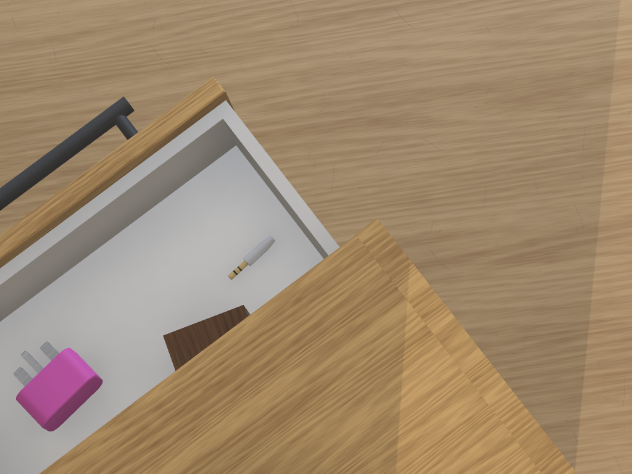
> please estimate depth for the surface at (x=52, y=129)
1588 millimeters.
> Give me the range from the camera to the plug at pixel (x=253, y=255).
1231 millimeters.
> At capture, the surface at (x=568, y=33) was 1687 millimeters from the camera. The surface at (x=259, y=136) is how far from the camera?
1692 millimeters.
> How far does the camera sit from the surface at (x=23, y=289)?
1310 millimeters.
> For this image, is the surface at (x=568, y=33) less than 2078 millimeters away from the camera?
Yes.
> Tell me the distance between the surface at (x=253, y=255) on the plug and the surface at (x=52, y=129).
436 millimeters.
